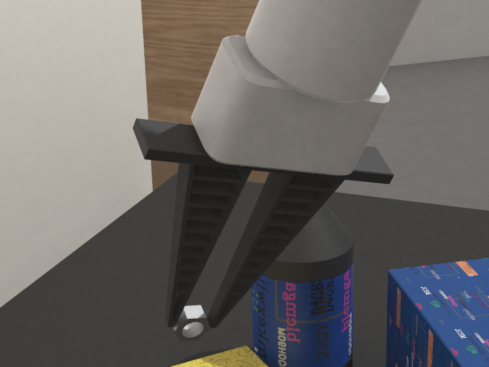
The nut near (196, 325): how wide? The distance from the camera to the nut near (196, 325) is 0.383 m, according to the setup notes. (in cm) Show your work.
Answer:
Distance from the camera = 38.3 cm, as given
Edges: (174, 331), (206, 316)
Size in the image = √((206 − 174)² + (331 − 316)²) = 35 px
Focal length ≈ 1020 px
Physical size = distance from the camera × size in the image / focal length = 38.3 × 35 / 1020 = 1.3 cm
